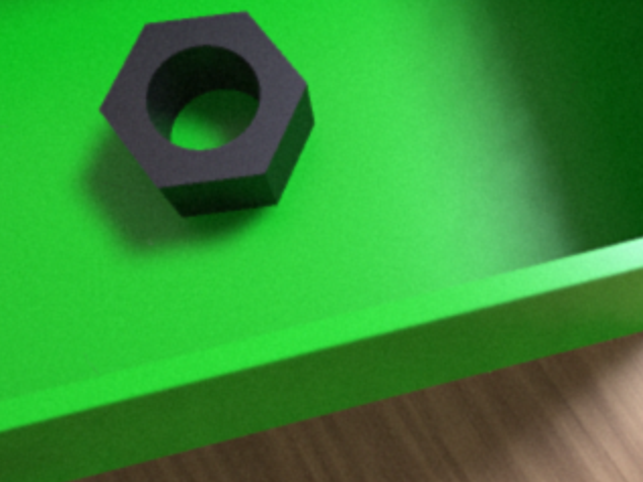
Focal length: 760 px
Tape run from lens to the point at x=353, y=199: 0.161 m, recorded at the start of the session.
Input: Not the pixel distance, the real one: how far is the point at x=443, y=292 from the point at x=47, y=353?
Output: 0.106 m
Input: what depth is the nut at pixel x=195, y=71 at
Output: 0.162 m
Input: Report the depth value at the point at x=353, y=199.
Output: 0.161 m
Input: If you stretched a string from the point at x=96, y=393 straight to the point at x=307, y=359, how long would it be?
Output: 0.021 m
